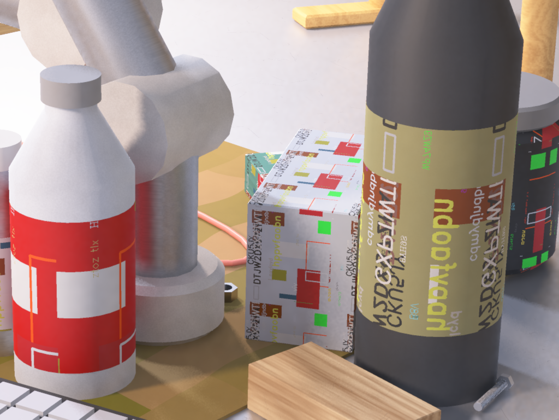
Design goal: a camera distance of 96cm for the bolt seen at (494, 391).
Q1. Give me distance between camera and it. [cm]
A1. 94.2

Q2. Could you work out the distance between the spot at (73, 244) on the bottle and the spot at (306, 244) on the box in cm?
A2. 13.6

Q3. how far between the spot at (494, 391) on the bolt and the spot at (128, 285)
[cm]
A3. 19.6

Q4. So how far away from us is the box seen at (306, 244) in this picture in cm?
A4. 97

